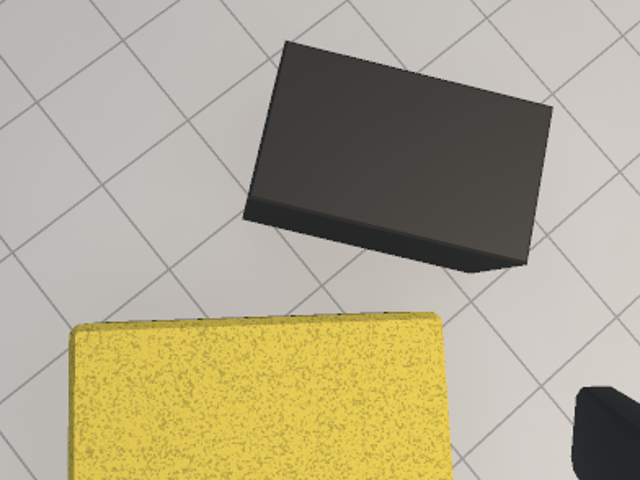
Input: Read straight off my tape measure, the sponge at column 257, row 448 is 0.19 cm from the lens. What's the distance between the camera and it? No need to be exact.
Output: 0.19 cm can't be right. It looks like about 0.19 metres.
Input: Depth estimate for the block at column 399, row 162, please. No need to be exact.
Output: 0.2 metres
